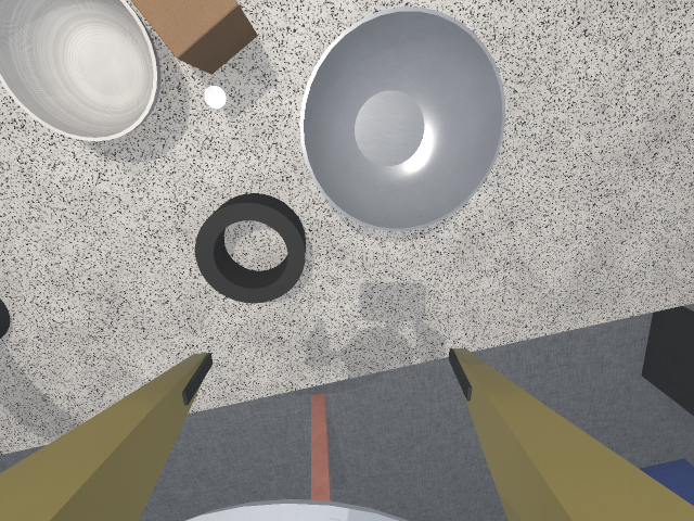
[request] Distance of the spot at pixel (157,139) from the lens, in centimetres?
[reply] 35.4
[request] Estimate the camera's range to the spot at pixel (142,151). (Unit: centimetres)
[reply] 35.7
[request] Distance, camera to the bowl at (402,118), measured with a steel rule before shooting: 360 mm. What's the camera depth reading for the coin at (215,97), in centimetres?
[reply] 33.8
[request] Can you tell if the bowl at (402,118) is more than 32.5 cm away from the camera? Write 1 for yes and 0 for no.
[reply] 1
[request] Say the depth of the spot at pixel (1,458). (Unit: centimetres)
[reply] 163.4
